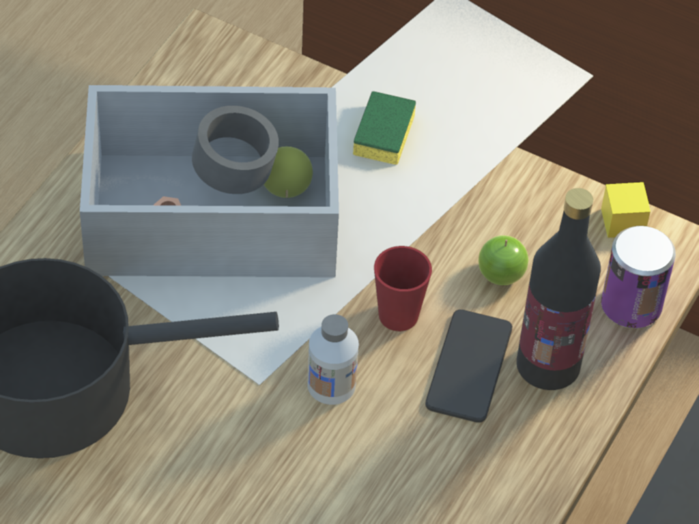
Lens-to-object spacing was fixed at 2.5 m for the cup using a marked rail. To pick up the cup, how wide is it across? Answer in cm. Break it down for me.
Distance from the camera = 250.0 cm (as stated)
Endpoints: (376, 288), (426, 288)
Apparent span = 426 - 376 = 50 px
Focal length ≈ 2180 px
True span = distance from the camera * apparent span / focal length = 250.0 * 50 / 2180 = 5.7 cm
